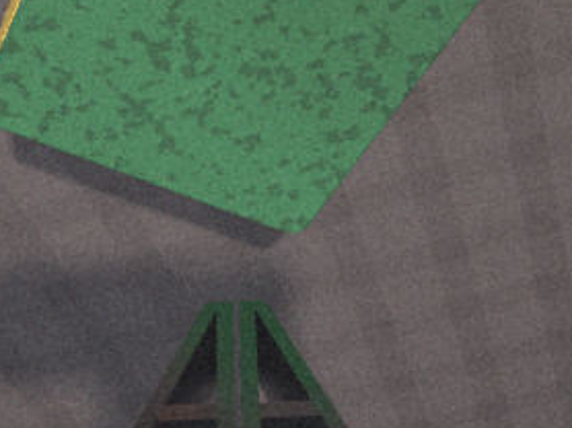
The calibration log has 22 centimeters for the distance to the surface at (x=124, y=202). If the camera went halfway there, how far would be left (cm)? 11 cm
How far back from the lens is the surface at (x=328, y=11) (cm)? 14.9 cm
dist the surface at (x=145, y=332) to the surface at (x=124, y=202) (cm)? 4.9 cm
